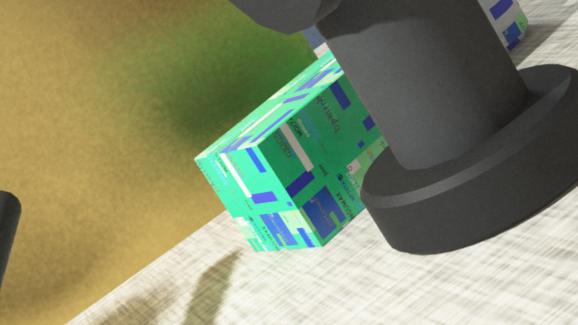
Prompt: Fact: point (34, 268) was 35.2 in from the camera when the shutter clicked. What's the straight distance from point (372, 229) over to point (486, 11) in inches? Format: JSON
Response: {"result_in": 9.4}

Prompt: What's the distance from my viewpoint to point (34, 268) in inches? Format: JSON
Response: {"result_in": 35.2}

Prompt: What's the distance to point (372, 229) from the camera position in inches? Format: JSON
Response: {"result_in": 27.7}

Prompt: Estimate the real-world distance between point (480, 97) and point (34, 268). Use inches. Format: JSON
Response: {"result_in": 17}

